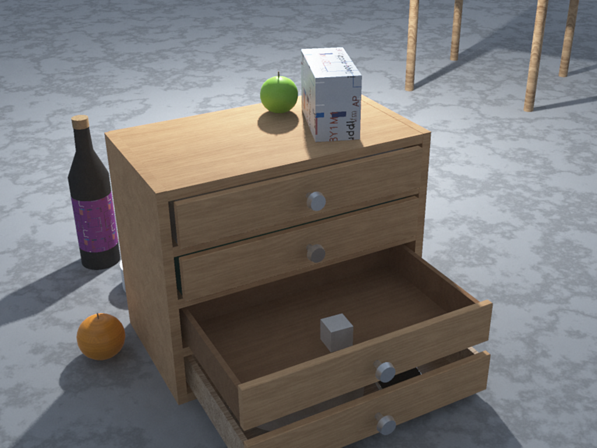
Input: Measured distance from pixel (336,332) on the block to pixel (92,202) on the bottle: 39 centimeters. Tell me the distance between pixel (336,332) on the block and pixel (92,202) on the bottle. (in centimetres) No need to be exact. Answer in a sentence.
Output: Taking depth into account, pixel (336,332) on the block and pixel (92,202) on the bottle are 39 centimeters apart.
